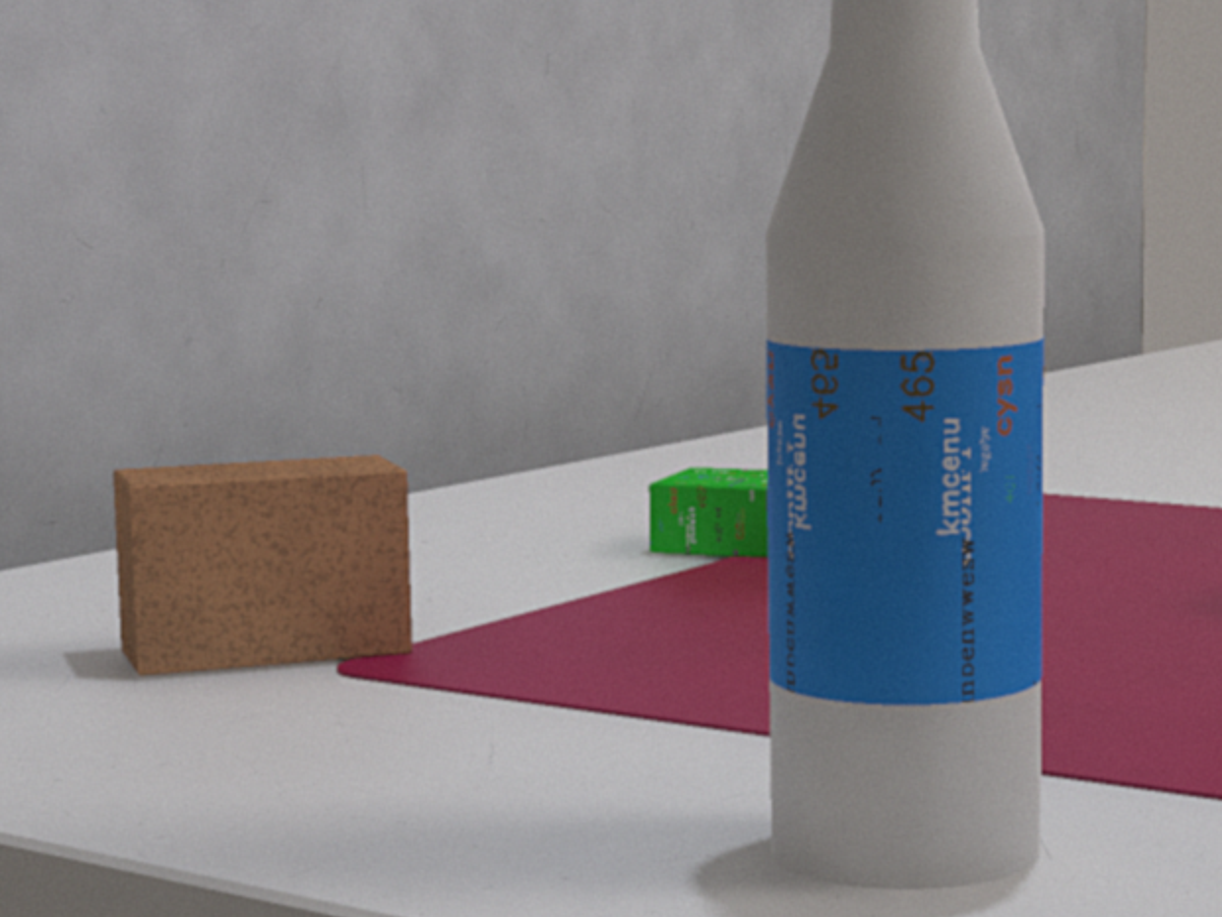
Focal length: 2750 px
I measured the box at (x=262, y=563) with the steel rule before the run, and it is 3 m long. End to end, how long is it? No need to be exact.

That 3 m doesn't fit this picture. I'd estimate 3 inches.

